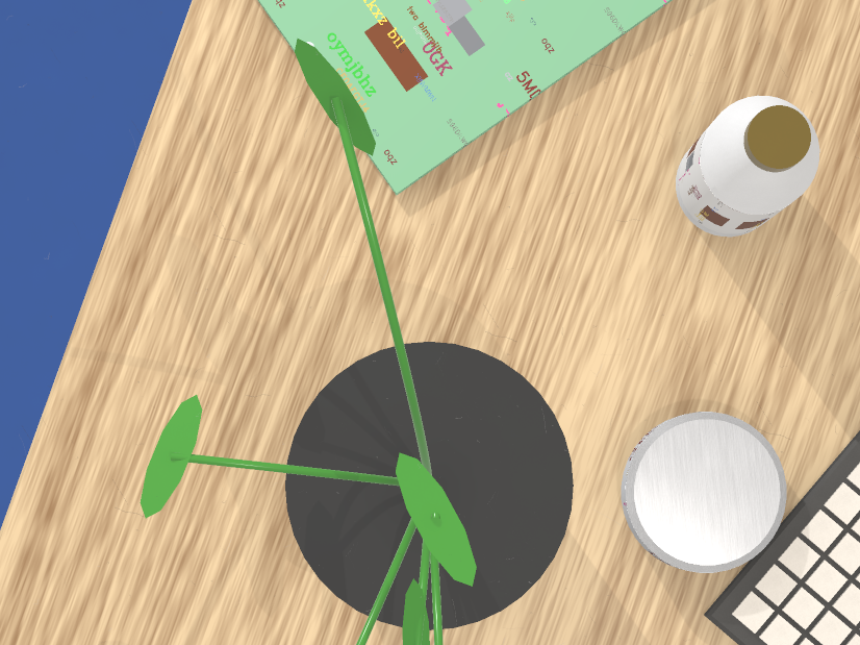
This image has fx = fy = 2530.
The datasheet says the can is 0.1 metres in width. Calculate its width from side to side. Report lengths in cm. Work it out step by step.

Physical span = 10.0 cm (as stated)
So the width is 10.0 cm.
